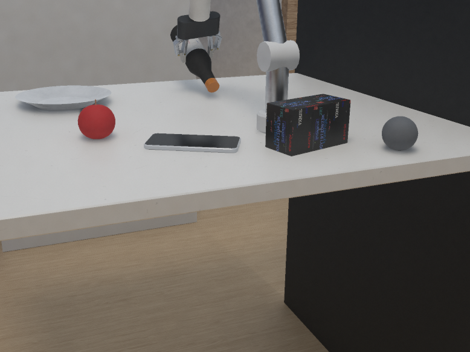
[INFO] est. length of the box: 14.6 centimetres
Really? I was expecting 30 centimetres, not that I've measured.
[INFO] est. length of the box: 14.6 centimetres
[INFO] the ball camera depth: 89.5 centimetres
